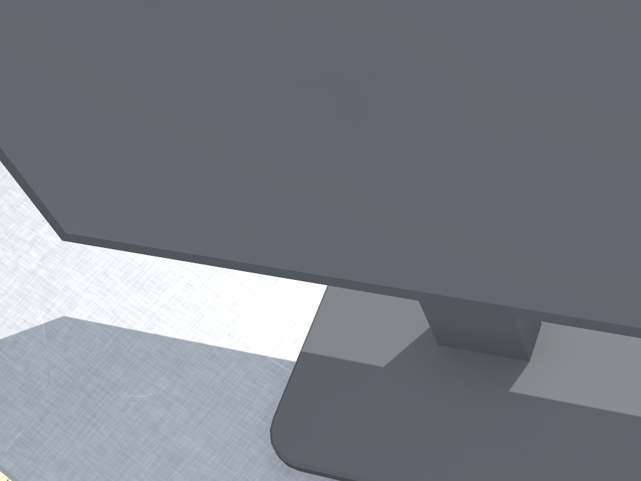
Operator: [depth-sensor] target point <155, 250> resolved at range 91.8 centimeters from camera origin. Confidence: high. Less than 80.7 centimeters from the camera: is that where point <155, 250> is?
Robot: no
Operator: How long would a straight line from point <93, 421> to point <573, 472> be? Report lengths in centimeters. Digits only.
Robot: 34.3
